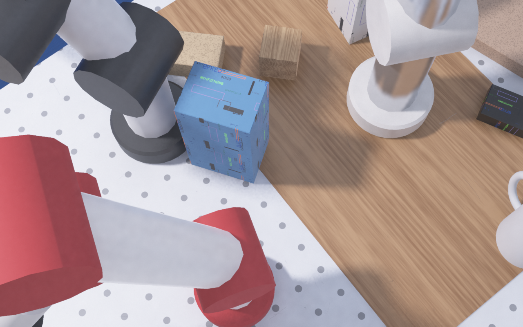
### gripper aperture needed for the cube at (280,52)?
Somewhere near 5.2 cm.

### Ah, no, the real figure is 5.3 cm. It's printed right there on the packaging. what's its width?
5.3 cm

